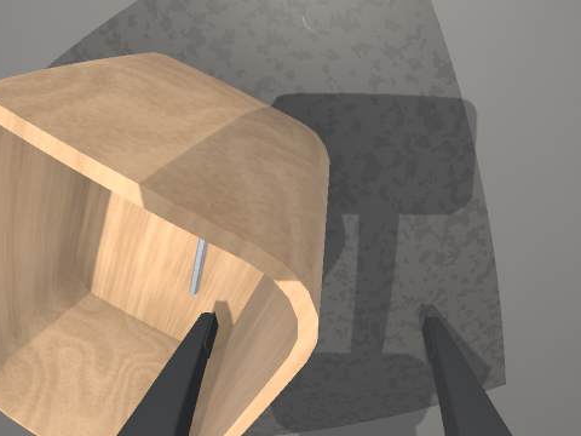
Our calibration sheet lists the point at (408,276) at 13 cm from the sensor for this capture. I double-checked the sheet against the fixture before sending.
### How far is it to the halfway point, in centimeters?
6.5 cm

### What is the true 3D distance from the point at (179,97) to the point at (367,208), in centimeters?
Approx. 6.9 cm

